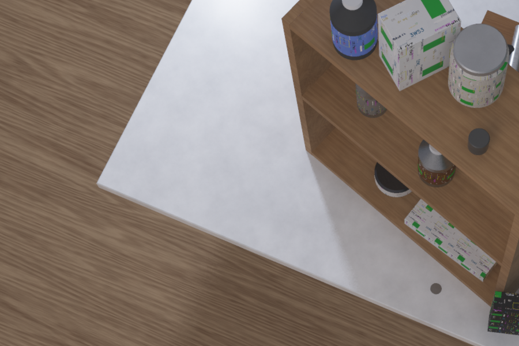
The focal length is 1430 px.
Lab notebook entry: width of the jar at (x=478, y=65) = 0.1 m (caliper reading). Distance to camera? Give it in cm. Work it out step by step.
Actual size = 10.0 cm (as stated)
Edges: (450, 63), (506, 68)
Apparent size = √((506 - 450)² + (68 - 63)²) = 56 px
Distance = focal length × actual size / apparent size = 1430 × 10.0 / 56 = 255.4 cm
